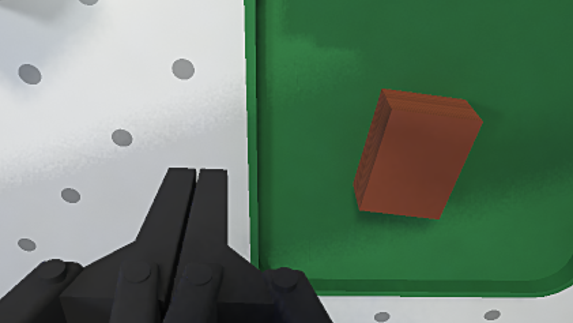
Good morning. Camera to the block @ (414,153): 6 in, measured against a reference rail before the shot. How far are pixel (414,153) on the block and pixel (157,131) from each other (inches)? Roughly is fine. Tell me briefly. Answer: Straight line: 4 in.
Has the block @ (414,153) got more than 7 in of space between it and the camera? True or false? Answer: False
